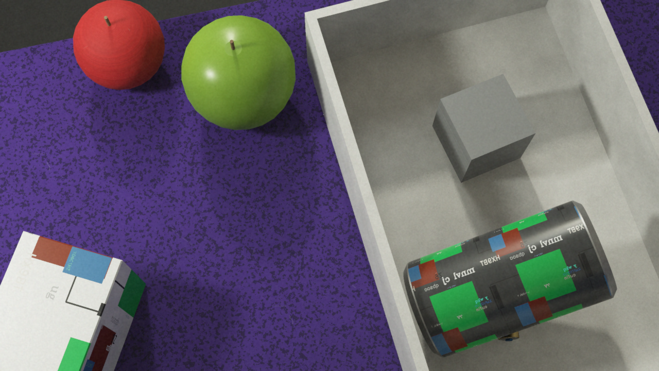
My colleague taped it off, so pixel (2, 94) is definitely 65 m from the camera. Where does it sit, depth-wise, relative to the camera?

Roughly 65 centimeters. The 65 m figure must have the wrong number or unit.

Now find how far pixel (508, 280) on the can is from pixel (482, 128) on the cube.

11.7 centimeters

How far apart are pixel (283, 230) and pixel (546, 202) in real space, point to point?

19.3 centimeters

